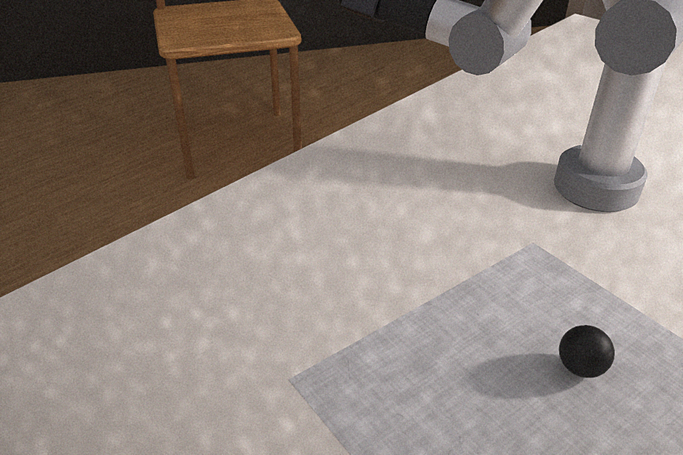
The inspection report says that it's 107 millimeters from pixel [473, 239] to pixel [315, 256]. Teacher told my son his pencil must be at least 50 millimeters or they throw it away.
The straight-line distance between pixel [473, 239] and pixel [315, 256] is 107 millimeters.
